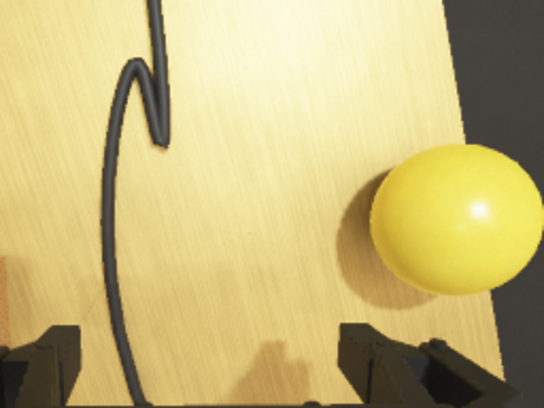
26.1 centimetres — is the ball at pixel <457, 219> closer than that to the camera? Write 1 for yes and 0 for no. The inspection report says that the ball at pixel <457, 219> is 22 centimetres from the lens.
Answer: 1.
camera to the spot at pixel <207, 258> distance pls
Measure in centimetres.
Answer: 26.7 centimetres.
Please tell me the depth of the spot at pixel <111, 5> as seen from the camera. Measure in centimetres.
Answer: 24.3 centimetres.
